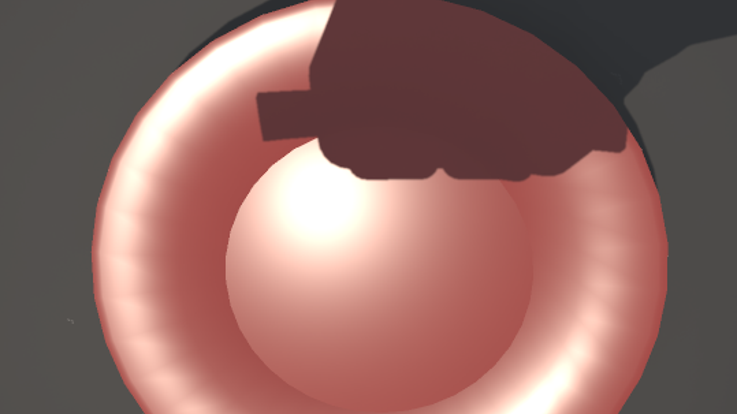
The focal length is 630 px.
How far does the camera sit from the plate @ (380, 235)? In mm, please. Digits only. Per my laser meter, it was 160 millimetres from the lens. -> 160
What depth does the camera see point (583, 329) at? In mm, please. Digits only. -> 159
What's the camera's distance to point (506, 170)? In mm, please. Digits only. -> 153
